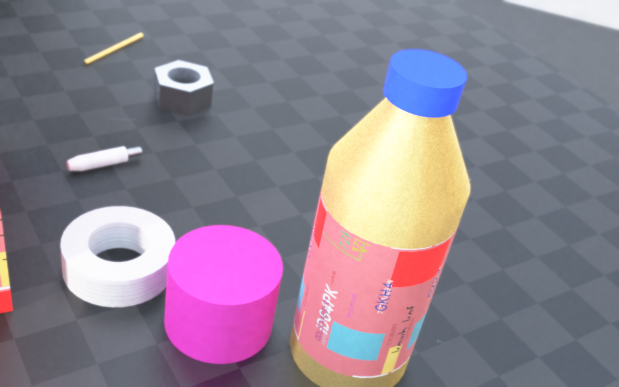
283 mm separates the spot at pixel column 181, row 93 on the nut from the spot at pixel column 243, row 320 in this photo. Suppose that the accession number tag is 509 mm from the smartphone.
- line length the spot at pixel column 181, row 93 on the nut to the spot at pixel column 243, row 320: 283 mm
